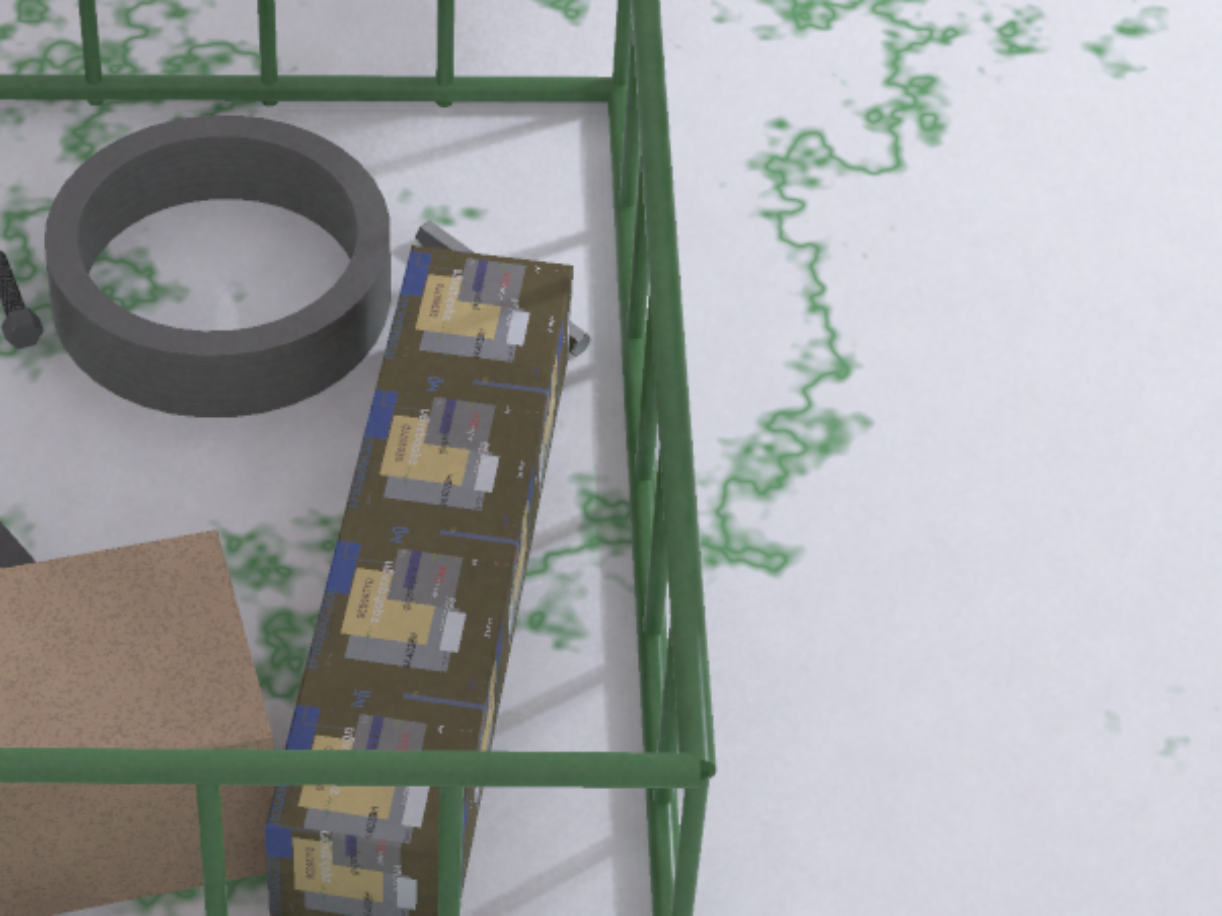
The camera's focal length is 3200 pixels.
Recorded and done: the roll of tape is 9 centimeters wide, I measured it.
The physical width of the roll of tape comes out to 9 centimeters.
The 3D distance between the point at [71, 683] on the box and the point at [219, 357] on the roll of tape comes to 14 centimeters.
